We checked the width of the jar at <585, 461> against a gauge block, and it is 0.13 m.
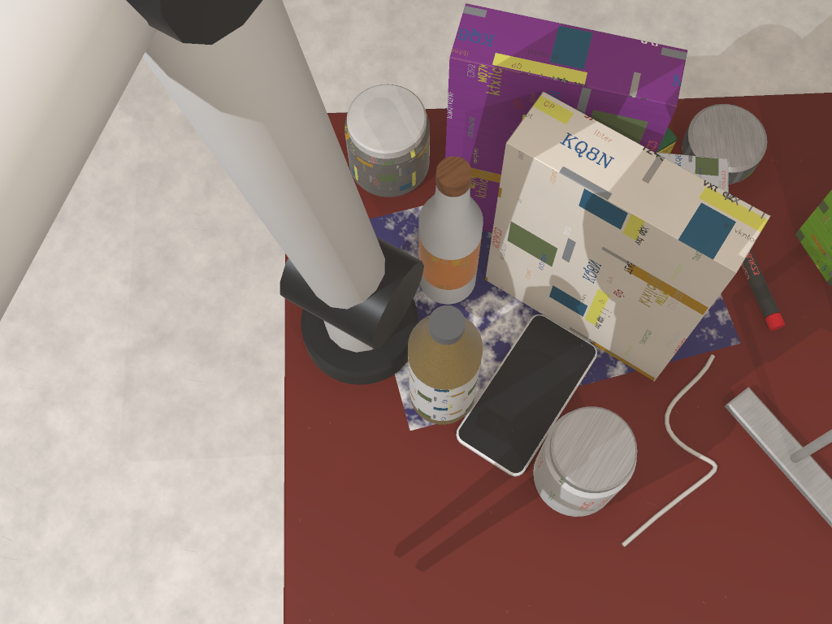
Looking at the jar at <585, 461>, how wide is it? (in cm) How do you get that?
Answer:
Actual span = 13.0 cm (your figure)
There's nothing to calculate: the width is 13.0 cm.
